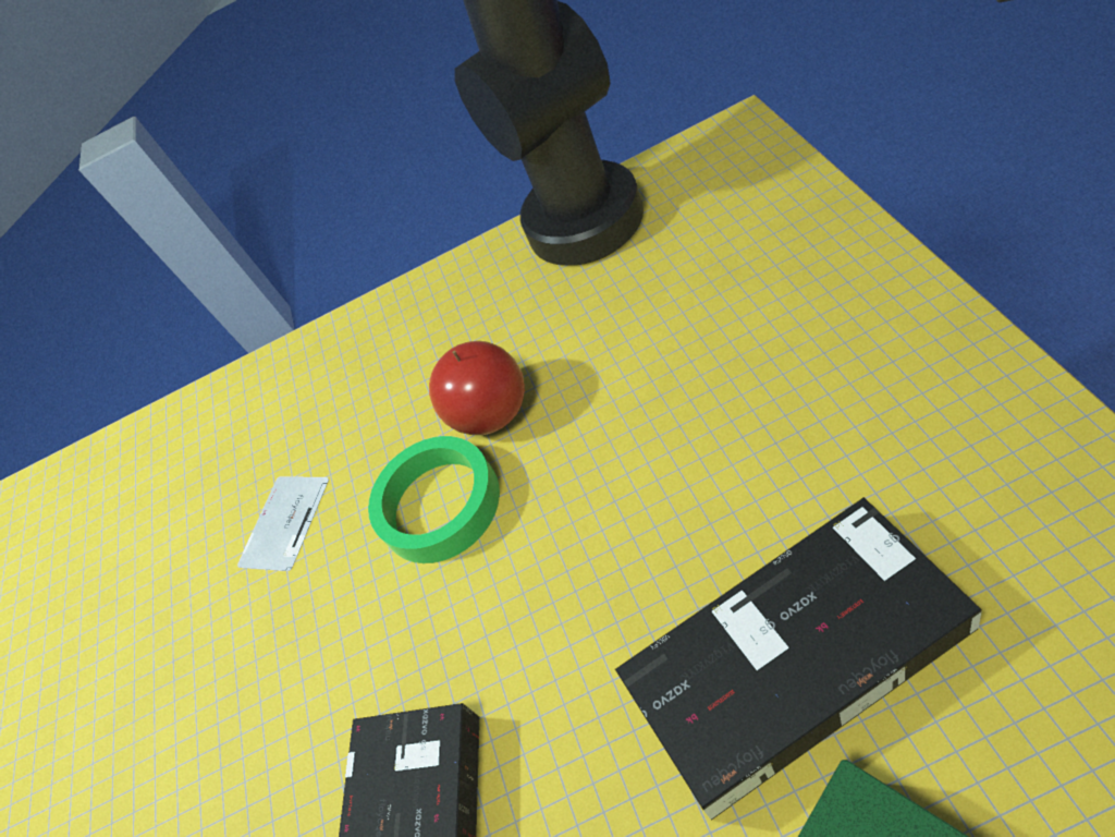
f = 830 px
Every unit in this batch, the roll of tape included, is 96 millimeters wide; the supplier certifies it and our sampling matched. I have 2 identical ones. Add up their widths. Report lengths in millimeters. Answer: 192
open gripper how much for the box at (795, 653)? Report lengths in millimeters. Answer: 94
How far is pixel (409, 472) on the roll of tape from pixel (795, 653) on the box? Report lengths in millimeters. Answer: 330
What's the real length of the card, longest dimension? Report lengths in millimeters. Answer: 83
